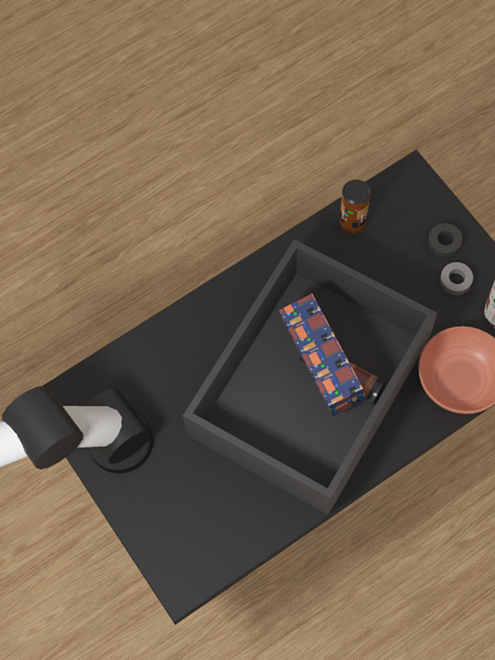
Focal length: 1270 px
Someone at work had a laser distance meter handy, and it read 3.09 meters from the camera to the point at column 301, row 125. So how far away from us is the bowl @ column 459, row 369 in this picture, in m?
2.19 meters
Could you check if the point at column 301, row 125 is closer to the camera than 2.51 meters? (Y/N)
N
